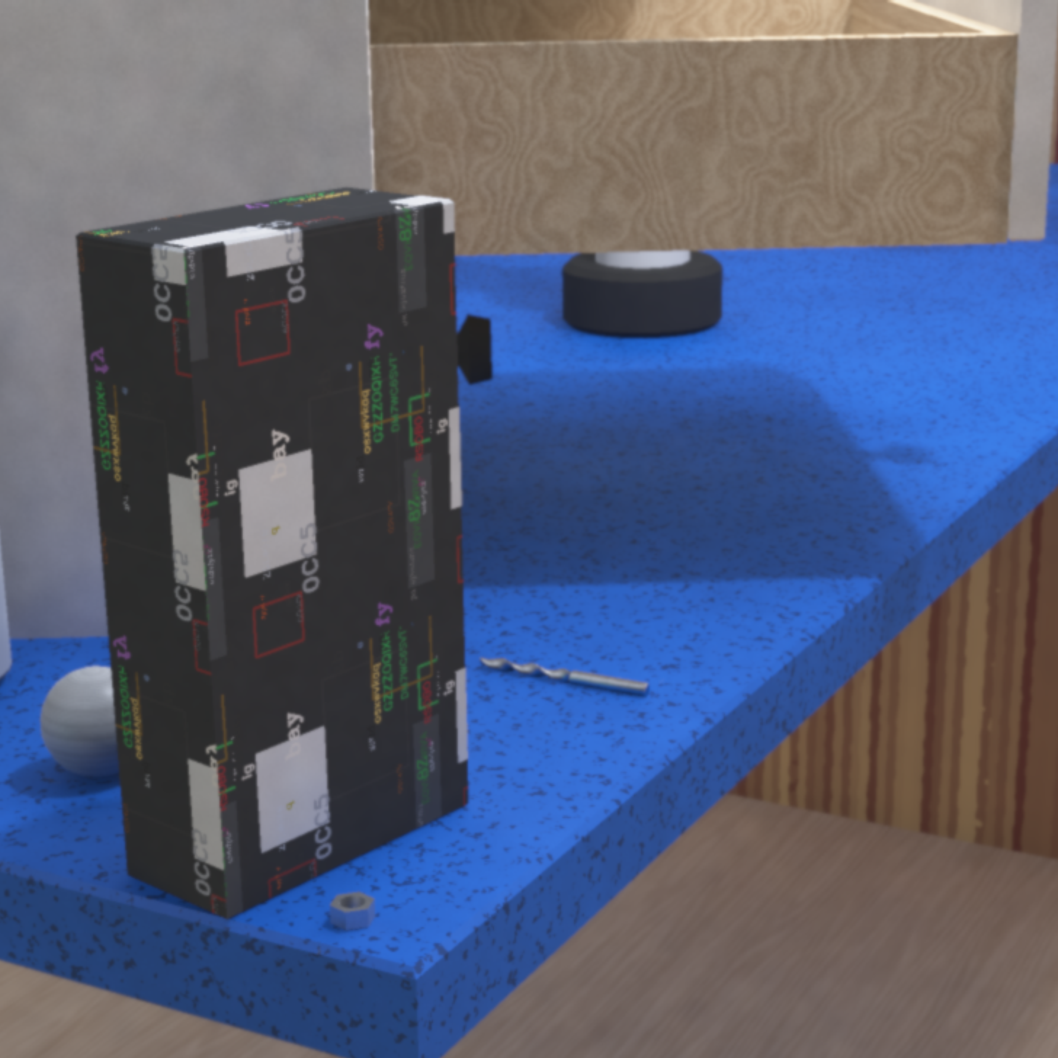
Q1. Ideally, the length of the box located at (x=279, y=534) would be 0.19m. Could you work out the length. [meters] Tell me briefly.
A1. I'd put the box located at (x=279, y=534) at 0.168m.

